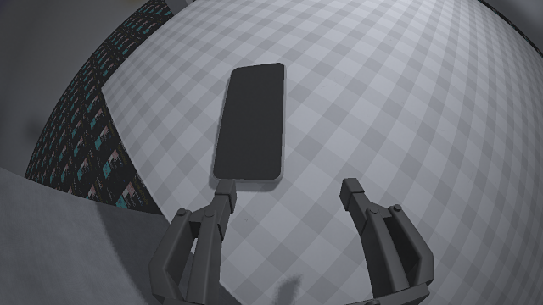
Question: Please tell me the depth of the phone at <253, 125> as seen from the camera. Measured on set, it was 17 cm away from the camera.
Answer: 17 cm.

